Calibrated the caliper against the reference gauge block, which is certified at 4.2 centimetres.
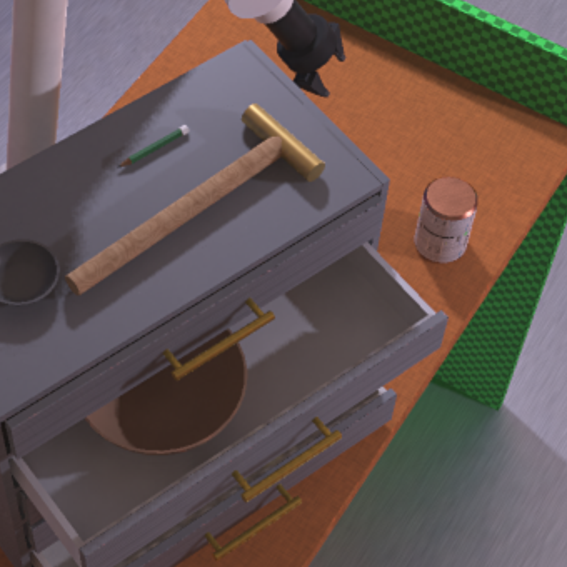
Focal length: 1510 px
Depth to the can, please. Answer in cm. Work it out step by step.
True span ≈ 7.2 cm
Edges: (419, 213), (471, 225)
Apparent span = √((471 - 419)² + (225 - 213)²) = 53 px
Depth = focal length · true span / apparent span = 1510 · 7.2 / 53 = 205.1 cm
